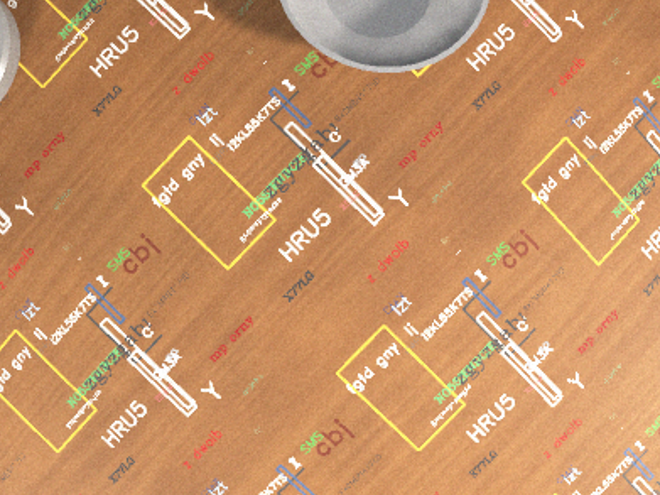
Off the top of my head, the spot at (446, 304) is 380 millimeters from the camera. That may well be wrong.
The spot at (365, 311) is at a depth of 425 millimeters.
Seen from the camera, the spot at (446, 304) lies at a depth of 427 millimeters.
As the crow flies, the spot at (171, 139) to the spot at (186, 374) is 137 millimeters.
